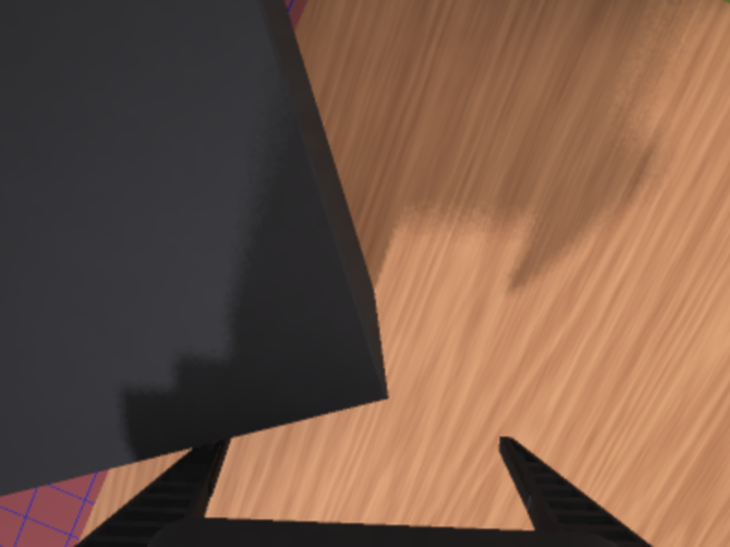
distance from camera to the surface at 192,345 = 11.5 cm.
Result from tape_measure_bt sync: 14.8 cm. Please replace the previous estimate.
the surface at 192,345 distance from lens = 14.8 cm.
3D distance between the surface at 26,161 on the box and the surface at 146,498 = 10.4 cm.
